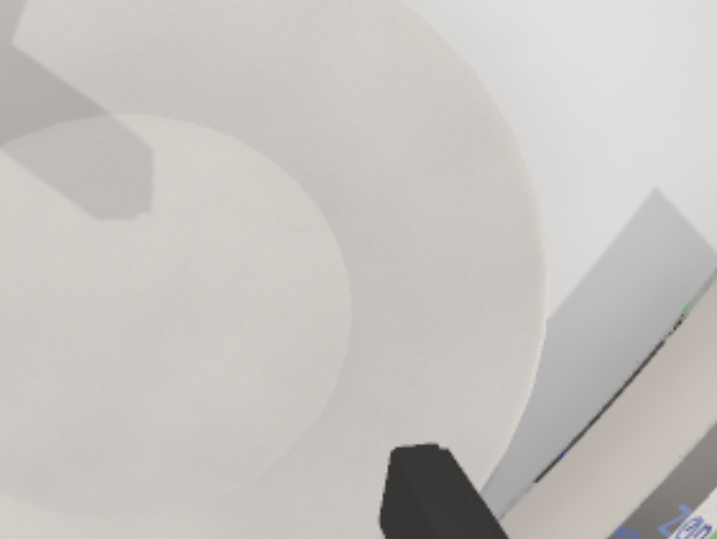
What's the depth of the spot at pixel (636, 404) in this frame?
20.3 cm

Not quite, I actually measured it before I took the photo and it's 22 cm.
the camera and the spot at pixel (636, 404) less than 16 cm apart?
nope

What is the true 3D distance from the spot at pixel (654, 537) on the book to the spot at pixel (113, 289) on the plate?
14.1 cm

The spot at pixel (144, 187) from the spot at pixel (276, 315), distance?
3.9 cm

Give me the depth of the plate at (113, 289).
17 cm

